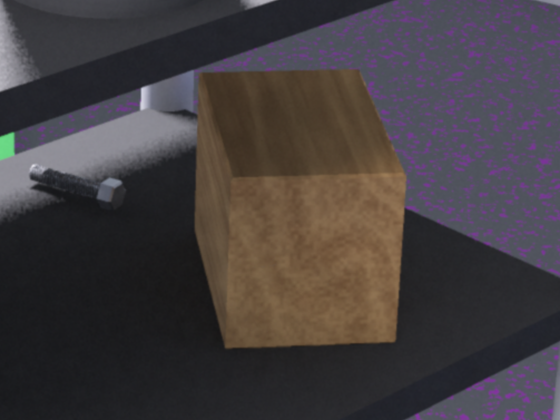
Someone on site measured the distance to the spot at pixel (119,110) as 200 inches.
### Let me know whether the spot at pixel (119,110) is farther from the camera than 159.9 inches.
yes

